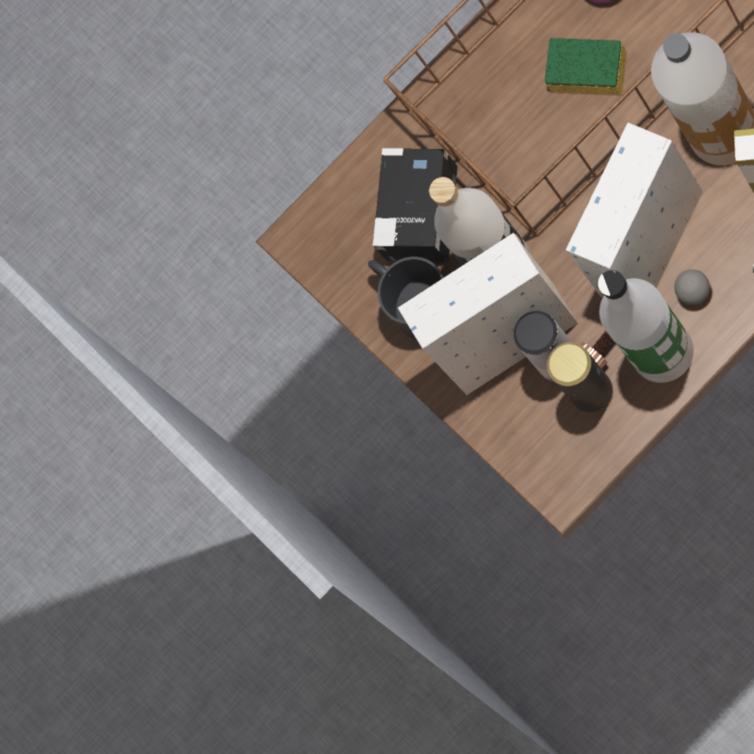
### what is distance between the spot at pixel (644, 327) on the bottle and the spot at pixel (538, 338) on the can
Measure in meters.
That's roughly 0.16 m.

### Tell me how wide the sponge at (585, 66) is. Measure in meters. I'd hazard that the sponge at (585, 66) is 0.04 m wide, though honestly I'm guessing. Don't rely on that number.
My estimate is 0.07 m.

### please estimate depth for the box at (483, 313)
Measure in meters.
4.76 m, roughly.

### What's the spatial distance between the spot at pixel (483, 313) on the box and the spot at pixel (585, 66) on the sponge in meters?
~0.4 m

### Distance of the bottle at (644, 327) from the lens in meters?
About 4.72 m from the camera.

